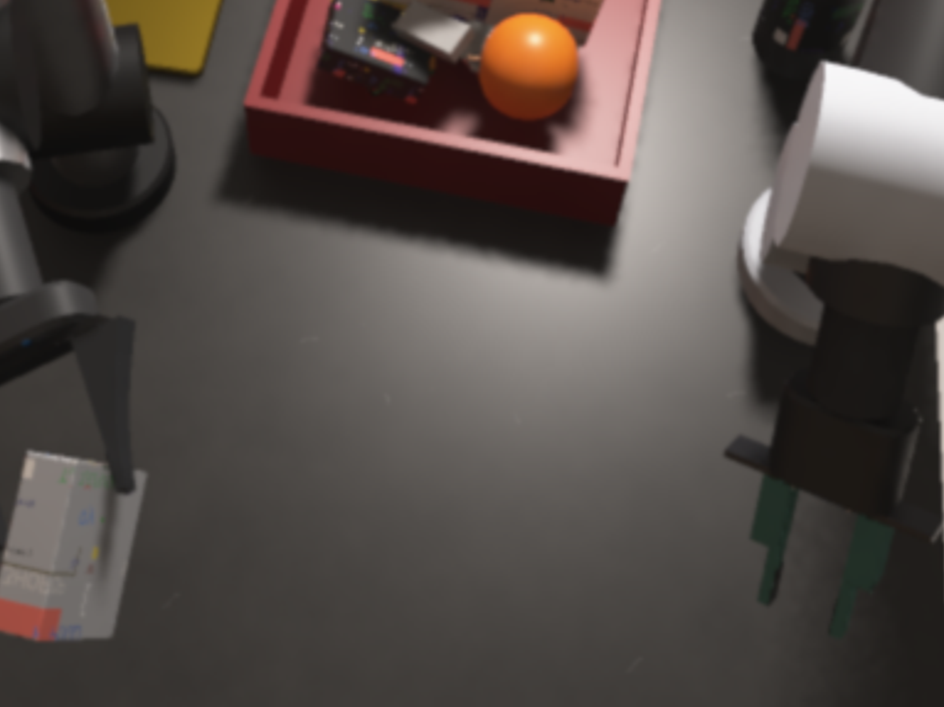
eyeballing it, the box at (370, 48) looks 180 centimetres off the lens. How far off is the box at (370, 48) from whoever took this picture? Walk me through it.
Actual size: about 8.8 cm
Edge pixels: (326, 25), (428, 63)
Size in the image = sqrt((428 - 326)^2 + (63 - 25)^2) = 109 px
Focal length: about 1610 px
Distance = focal length * actual size / size in the image = 1610 * 8.8 / 109 = 130.0 cm
